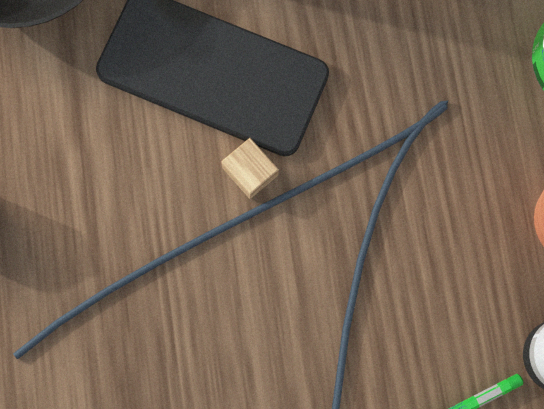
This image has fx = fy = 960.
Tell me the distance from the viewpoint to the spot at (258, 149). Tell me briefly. 0.645 metres or so.
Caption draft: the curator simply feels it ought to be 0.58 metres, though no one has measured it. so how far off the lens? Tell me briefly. Estimated at 0.645 metres.
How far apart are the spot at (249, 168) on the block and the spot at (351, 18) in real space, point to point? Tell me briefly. Roughly 0.136 metres.
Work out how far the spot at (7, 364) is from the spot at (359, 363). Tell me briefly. I'd say 0.232 metres.
